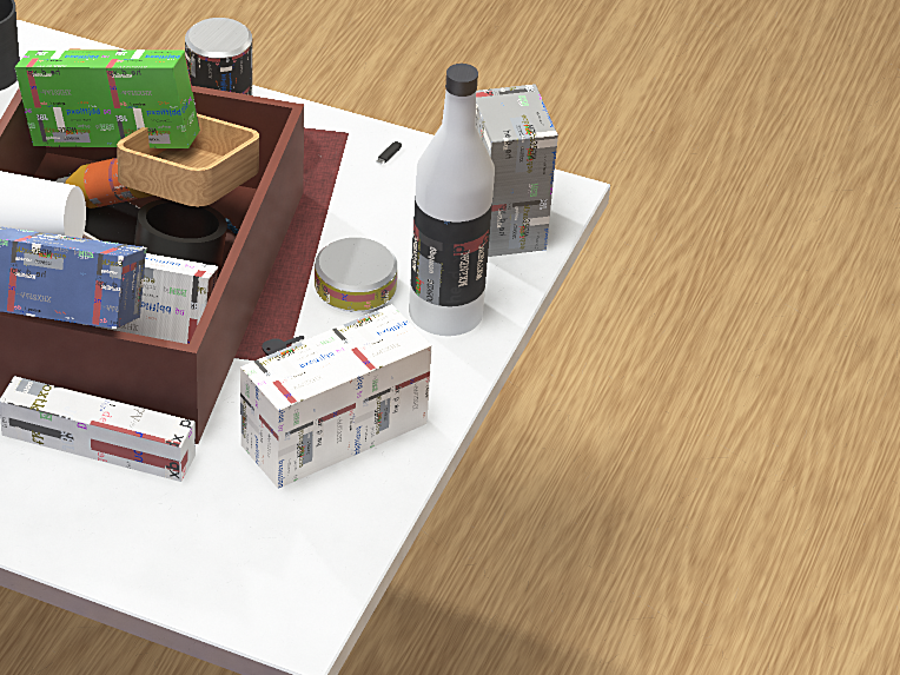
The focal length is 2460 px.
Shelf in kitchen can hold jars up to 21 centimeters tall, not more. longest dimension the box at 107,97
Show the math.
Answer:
Distance ~ 255.2 cm
Endpoints: (22, 99), (193, 99)
Size in the image = 193 - 22 = 171 px
Actual size = distance * size in the image / focal length = 255.2 * 171 / 2460 = 17.7 cm
